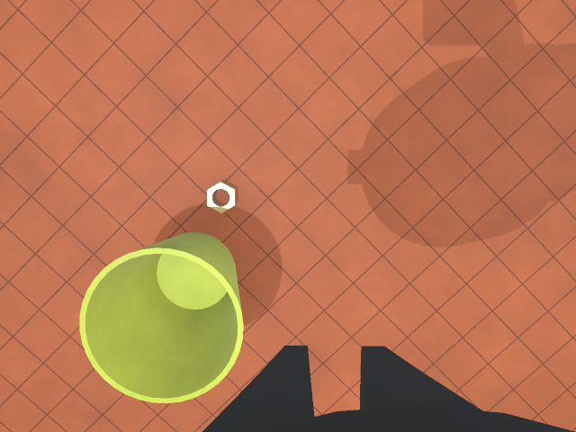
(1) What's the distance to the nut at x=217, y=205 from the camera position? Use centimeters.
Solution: 35.9 centimeters
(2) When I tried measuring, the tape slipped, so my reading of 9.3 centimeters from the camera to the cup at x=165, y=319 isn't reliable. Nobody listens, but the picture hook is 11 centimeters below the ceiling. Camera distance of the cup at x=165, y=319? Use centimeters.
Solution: 35.3 centimeters
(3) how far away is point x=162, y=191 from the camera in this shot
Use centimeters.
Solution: 36.7 centimeters
